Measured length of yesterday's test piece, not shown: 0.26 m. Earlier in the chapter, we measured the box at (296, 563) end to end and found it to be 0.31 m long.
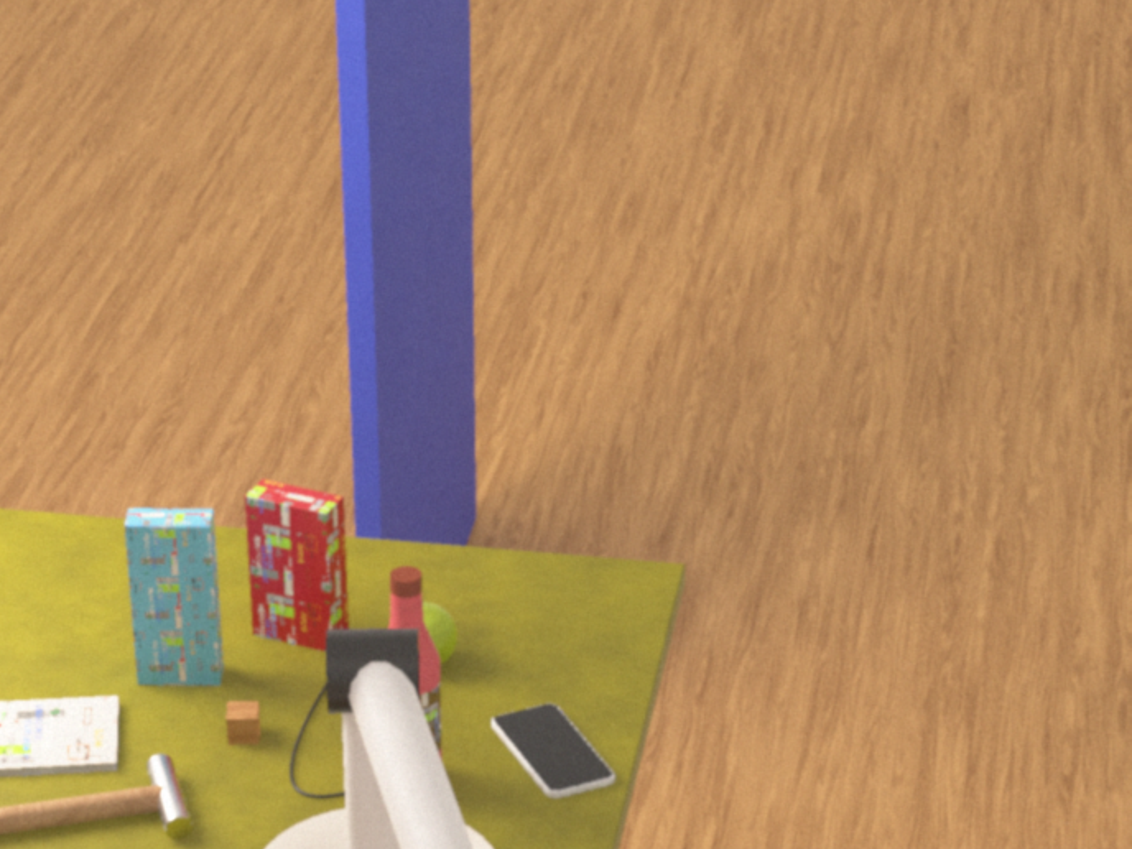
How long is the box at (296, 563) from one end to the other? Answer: 0.31 m
